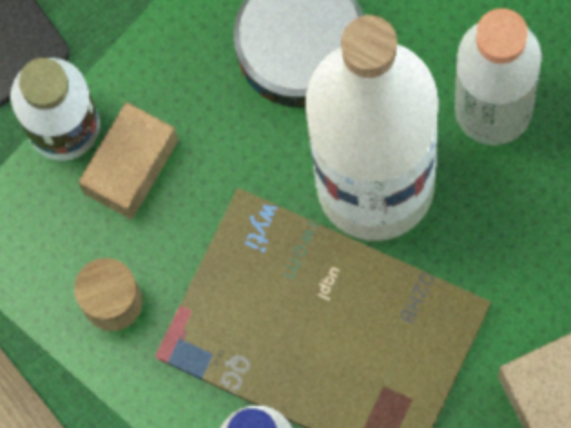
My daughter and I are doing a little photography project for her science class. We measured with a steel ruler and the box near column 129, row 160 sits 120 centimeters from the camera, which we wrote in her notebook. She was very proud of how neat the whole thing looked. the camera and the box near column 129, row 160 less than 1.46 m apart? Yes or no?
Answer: yes
